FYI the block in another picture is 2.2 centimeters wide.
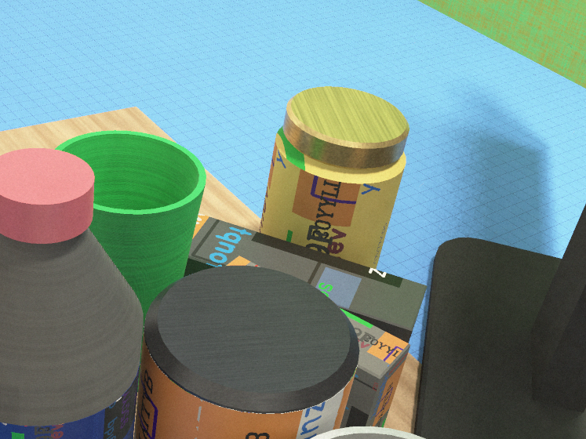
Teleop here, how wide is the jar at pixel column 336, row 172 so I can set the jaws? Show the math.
Distance ≈ 46.6 cm
Edge pixels: (273, 153), (398, 188)
Span in the image = √((398 - 273)² + (188 - 153)²) = 130 px
Focal length ≈ 920 px
Physical span = distance × span in the image / focal length = 46.6 × 130 / 920 = 6.6 cm
